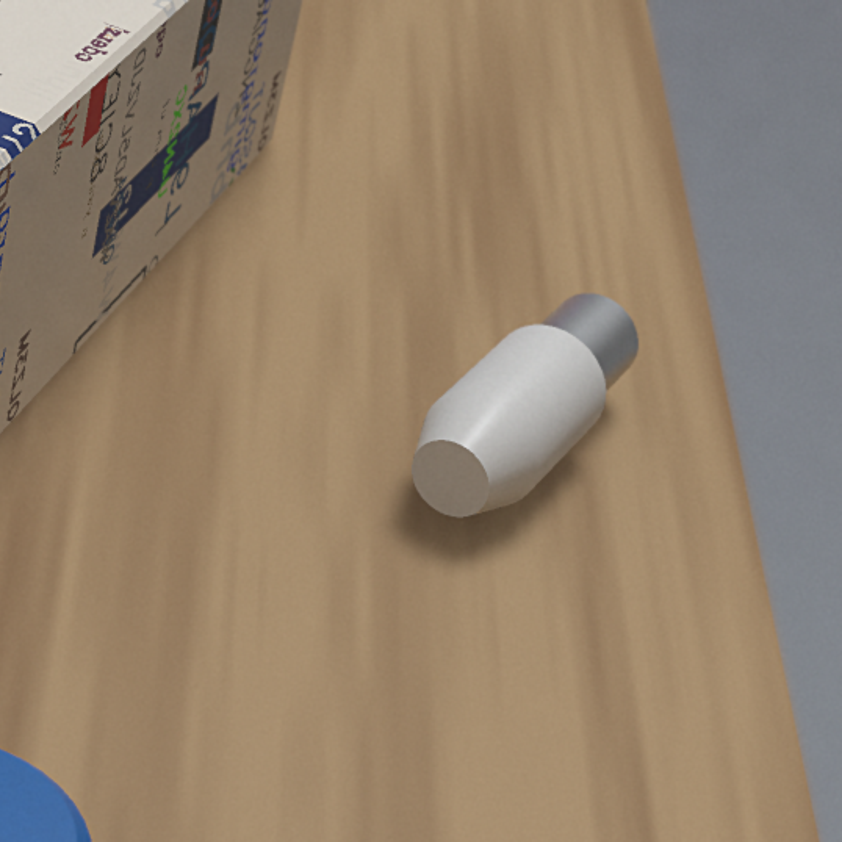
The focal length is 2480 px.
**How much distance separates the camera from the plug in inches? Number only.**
10

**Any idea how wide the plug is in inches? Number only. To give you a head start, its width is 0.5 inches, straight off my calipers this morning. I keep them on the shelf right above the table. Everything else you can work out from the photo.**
0.5

